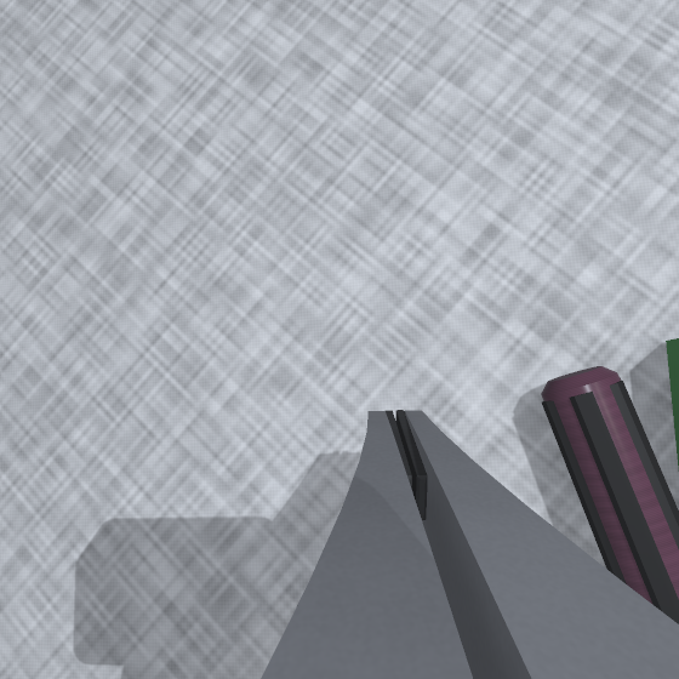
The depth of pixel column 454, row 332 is 6 inches.
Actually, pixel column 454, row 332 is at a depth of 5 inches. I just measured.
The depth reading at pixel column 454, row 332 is 5 inches.
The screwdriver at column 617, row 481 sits 4 inches from the camera.
